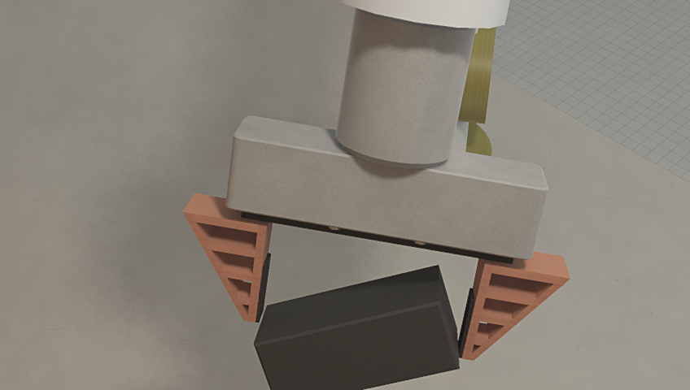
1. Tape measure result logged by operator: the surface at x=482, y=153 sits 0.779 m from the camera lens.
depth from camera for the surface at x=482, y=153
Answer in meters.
0.779 m.
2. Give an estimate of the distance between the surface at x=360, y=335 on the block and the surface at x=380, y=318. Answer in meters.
I get 0.01 m.
